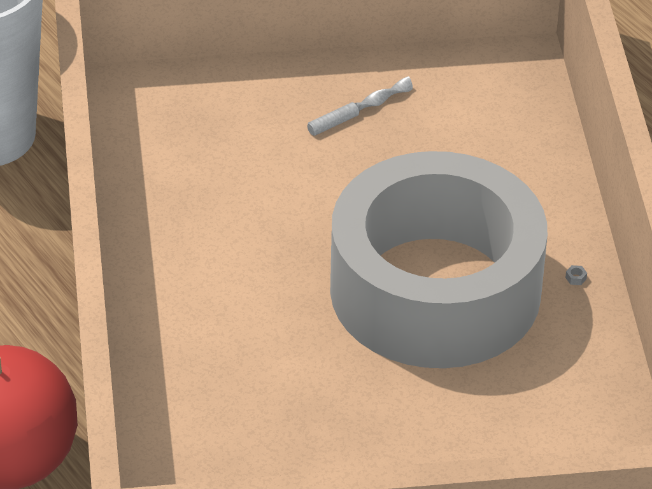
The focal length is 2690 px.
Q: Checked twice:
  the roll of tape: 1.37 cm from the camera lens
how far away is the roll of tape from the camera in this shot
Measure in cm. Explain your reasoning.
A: 1.37 cm can't be right, so I'll go by the picture.
True size ≈ 10.8 cm
Endpoints: (331, 255), (543, 263)
Apparent size = √((543 − 331)² + (263 − 255)²) = 212 px
Depth = focal length × true size / apparent size = 2690 × 10.8 / 212 = 137.0 cm
